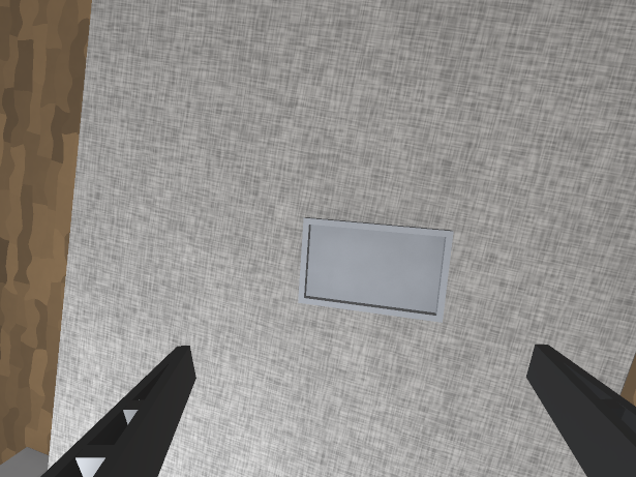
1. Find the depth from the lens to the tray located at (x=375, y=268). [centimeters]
approximately 28.7 cm
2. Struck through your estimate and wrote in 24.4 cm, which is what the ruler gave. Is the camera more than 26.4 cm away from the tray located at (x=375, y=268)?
no
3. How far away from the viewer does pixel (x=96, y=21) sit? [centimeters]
approximately 27 cm
